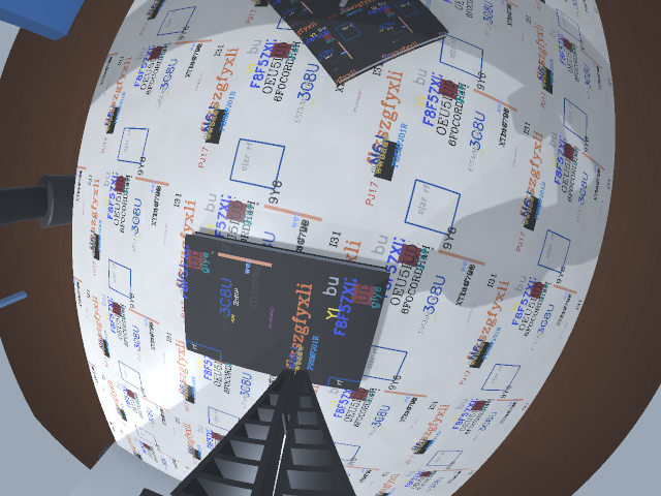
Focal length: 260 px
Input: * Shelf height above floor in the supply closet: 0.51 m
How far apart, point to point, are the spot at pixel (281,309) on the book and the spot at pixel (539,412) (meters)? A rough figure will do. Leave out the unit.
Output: 1.86
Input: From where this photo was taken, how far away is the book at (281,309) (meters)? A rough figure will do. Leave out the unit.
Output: 0.25
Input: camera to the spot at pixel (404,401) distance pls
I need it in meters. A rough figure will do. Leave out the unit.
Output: 0.28
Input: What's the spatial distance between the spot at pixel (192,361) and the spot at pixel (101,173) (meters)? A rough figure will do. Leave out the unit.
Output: 0.28
